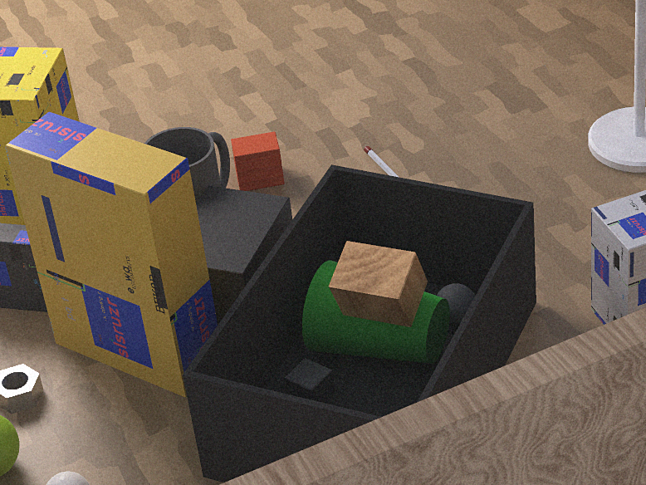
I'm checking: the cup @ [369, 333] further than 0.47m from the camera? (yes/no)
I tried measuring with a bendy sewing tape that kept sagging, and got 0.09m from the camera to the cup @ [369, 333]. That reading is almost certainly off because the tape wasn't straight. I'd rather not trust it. yes
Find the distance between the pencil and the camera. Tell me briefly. Somewhere near 1.79m.
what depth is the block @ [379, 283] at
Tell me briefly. That's 1.45m.
